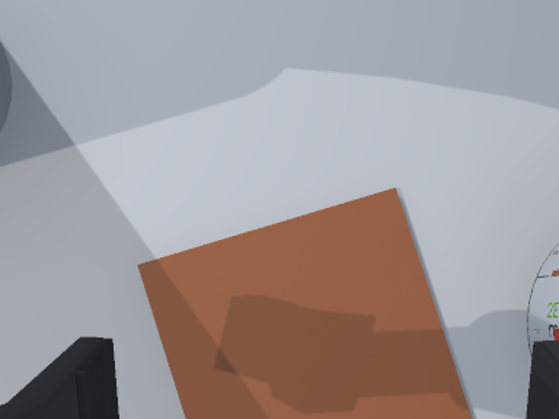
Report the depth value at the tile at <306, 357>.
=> 19.1 cm
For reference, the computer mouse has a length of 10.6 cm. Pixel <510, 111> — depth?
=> 21.4 cm
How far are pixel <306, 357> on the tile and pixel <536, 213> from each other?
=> 8.9 cm
